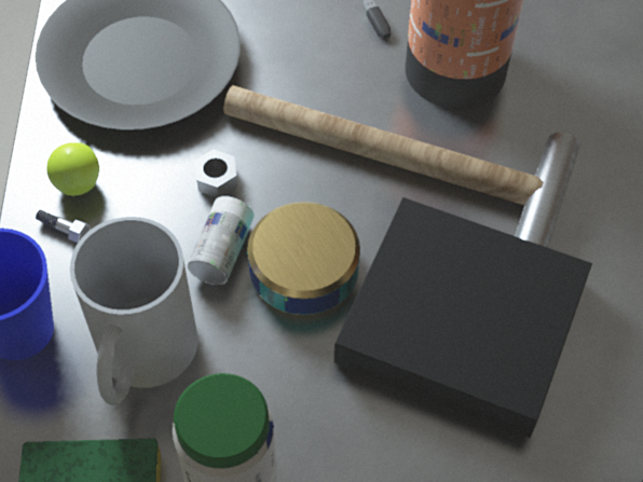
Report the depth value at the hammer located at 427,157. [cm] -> 92
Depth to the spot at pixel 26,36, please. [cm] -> 197.6
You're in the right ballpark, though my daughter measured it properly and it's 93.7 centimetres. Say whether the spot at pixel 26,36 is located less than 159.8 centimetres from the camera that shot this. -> yes
